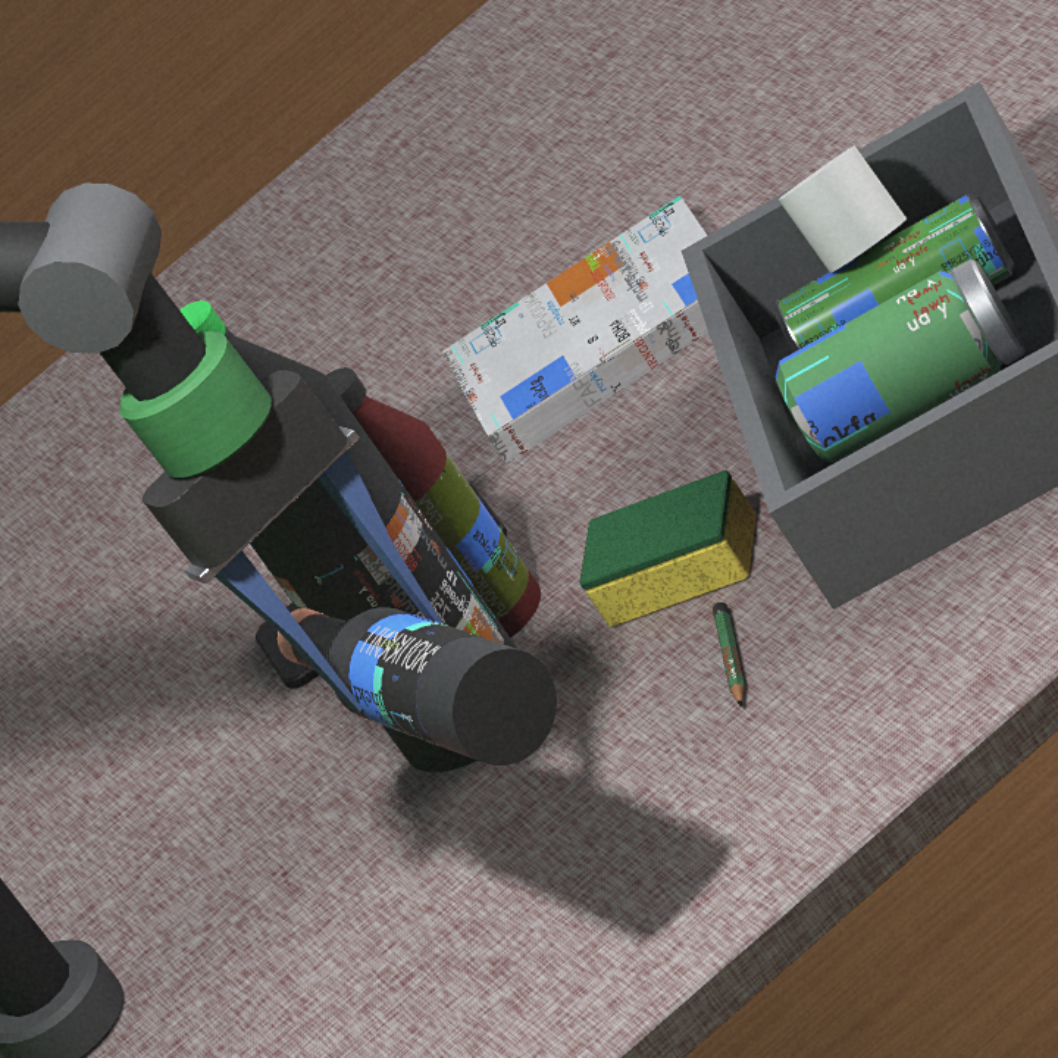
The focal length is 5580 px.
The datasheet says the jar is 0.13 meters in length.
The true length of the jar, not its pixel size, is 0.13 meters.
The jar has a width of 0.06 meters.
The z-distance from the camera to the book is 3.34 meters.
